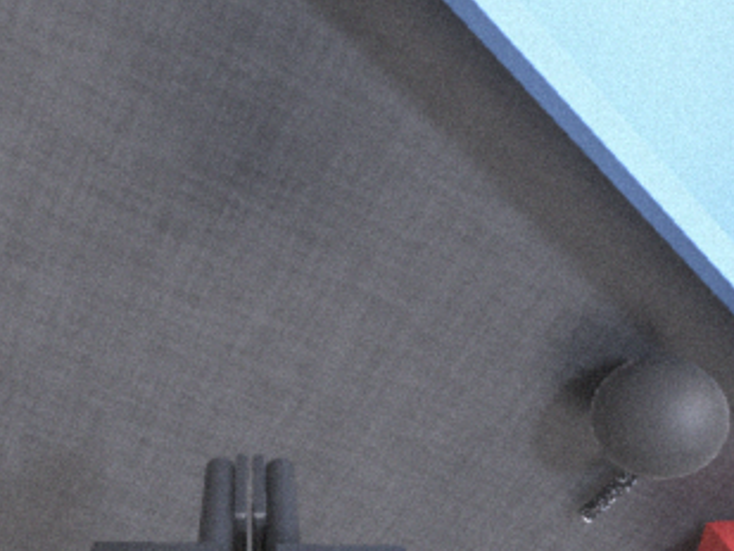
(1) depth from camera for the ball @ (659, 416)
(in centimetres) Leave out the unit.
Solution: 19.1
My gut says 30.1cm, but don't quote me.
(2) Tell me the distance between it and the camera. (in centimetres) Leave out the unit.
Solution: 19.1
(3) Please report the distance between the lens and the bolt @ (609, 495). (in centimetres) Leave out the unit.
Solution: 22.5
